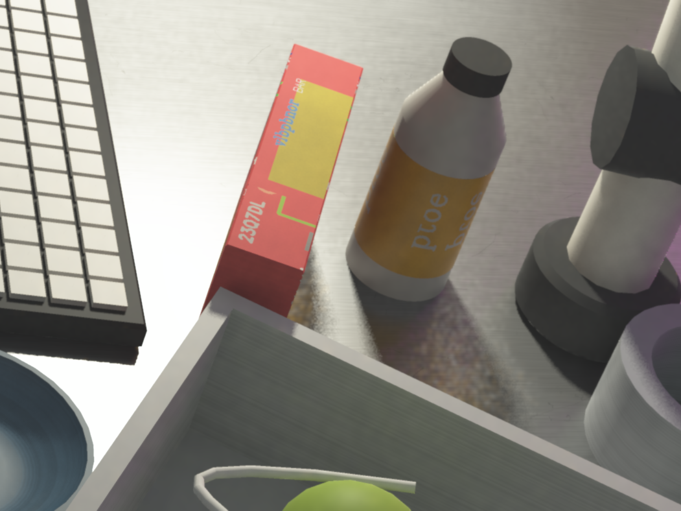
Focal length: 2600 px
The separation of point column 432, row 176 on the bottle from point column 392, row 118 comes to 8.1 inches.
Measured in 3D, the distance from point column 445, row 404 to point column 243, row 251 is 5.1 inches.
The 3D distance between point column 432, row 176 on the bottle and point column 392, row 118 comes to 8.1 inches.
